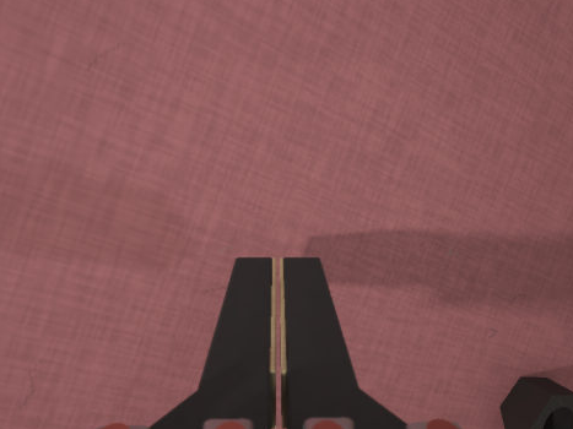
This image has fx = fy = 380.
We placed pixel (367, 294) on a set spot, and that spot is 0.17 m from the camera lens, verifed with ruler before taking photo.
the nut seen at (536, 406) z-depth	0.19 m
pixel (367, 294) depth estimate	0.17 m
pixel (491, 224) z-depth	0.19 m
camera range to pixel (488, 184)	0.18 m
